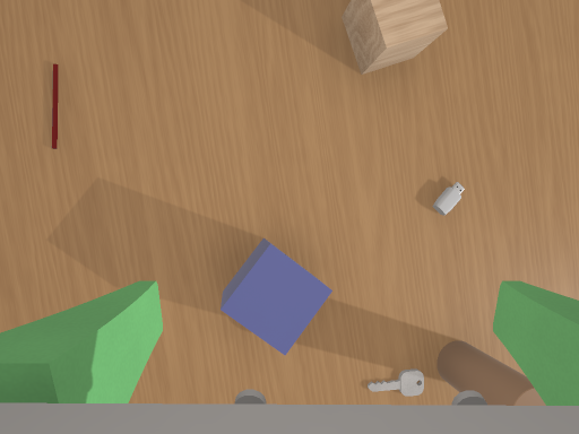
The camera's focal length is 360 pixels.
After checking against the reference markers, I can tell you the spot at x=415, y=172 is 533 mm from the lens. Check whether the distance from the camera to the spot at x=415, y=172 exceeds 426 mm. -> yes
